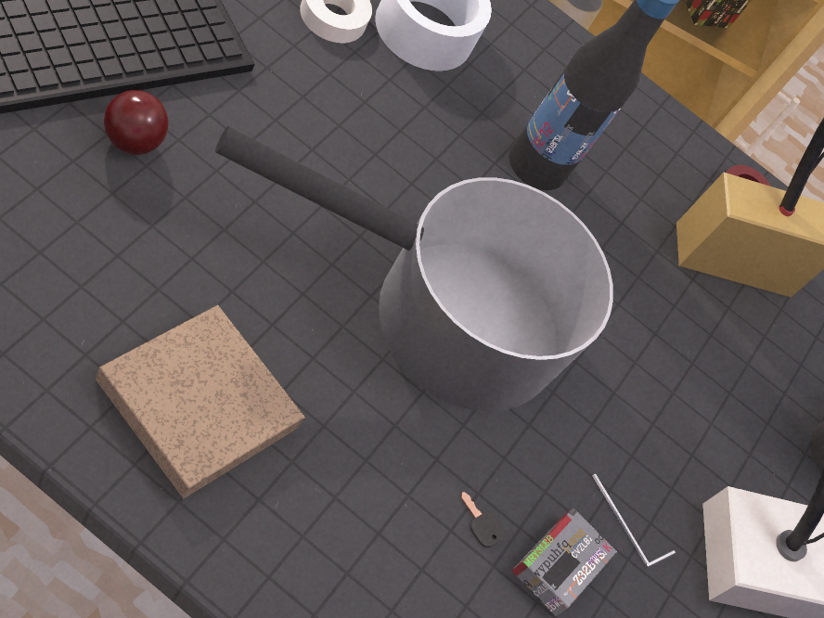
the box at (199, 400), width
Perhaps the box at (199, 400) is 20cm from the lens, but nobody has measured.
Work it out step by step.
Distance ≈ 92.9 cm
Edge pixels: (140, 440), (257, 354)
Apparent size = √((257 - 140)² + (440 - 354)²) = 145 px
Focal length ≈ 1240 px
Physical size = distance · apparent size / focal length = 92.9 · 145 / 1240 = 10.9 cm
